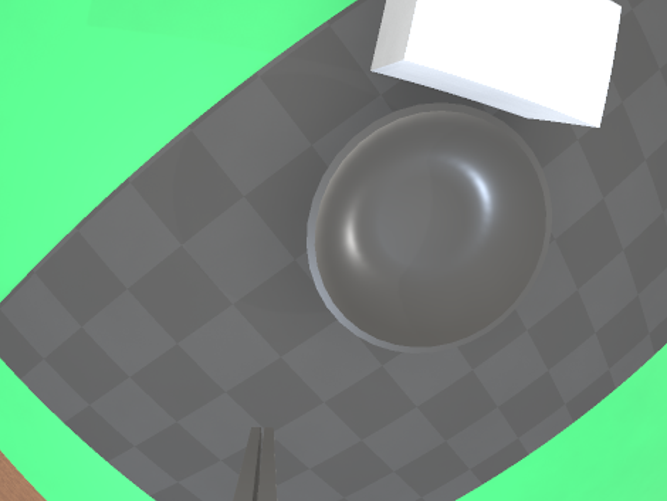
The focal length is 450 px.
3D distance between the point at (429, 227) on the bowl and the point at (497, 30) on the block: 9.3 cm
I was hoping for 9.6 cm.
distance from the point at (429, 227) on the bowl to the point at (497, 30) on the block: 9.3 cm
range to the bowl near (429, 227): 19.4 cm
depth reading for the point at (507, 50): 12.3 cm
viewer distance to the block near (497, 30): 12.1 cm
